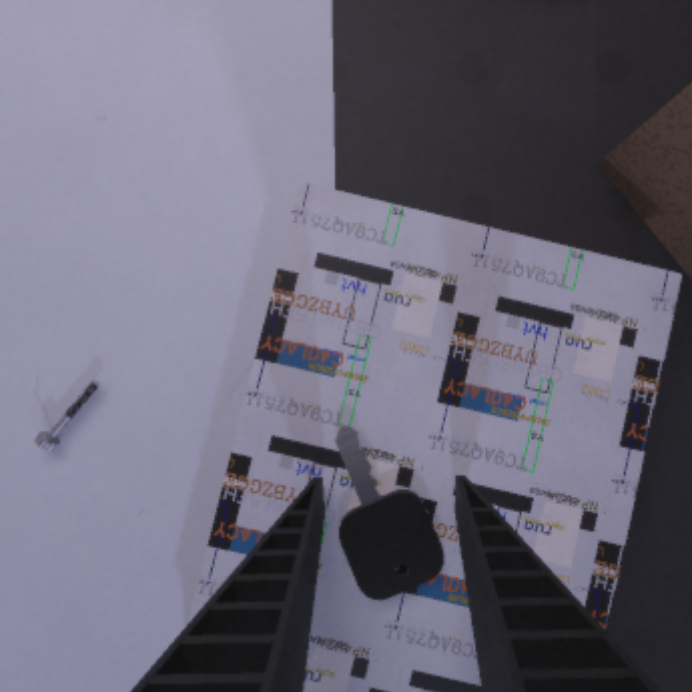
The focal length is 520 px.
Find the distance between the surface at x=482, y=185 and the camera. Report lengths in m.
0.182 m

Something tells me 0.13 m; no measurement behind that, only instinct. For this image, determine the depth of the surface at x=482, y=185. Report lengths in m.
0.182 m

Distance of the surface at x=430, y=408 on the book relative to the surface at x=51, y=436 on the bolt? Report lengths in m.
0.128 m

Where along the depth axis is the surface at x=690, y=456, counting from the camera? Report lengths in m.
0.176 m

